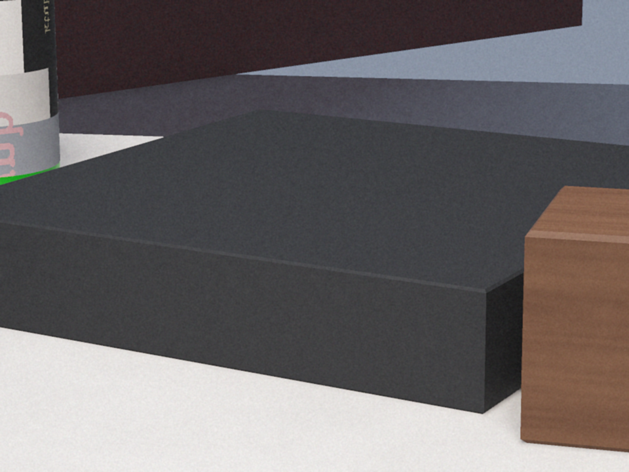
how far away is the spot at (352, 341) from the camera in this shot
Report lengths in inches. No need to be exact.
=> 21 inches.
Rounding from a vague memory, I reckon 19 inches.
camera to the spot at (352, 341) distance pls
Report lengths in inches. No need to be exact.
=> 21 inches.
